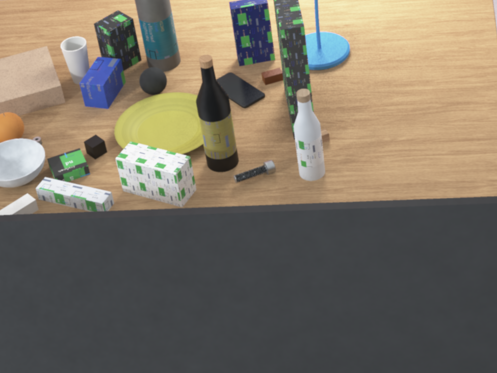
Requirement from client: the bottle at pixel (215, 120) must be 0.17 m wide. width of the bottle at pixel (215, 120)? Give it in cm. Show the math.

Distance from the camera ≈ 298.5 cm
Opposite edges: (198, 116), (230, 110)
Apparent size = sqrt((230 - 198)^2 + (116 - 110)^2) = 33 px
Focal length ≈ 1310 px
True size = distance from the camera * apparent size / focal length = 298.5 * 33 / 1310 = 7.5 cm
